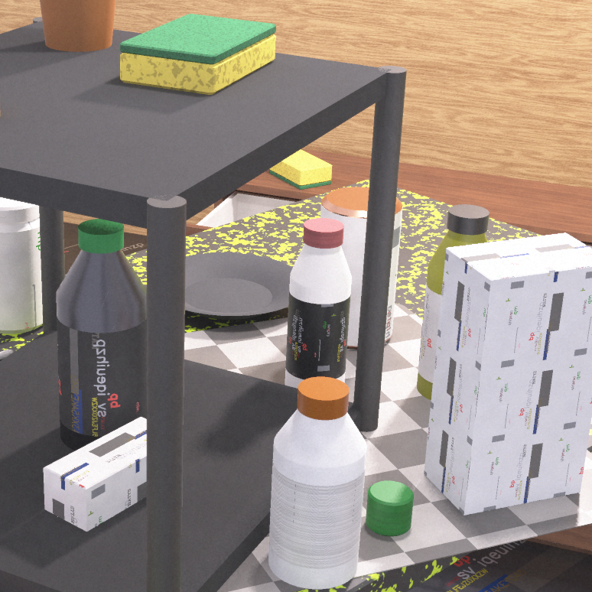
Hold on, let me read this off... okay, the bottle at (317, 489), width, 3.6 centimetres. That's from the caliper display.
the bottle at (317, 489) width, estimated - 3.6 centimetres
